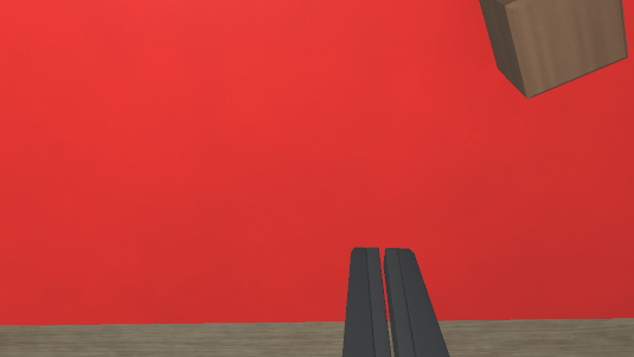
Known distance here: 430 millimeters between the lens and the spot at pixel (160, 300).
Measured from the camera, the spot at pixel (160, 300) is 430 millimeters away.
